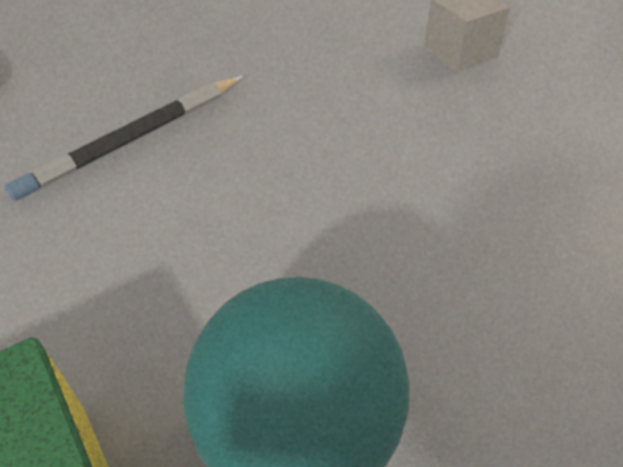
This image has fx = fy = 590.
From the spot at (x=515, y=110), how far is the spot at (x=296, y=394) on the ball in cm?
around 20 cm
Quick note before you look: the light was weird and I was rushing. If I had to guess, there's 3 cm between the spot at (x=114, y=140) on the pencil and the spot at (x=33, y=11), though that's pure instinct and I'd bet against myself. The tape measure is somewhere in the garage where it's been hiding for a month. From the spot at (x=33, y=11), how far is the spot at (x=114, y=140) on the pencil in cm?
around 15 cm
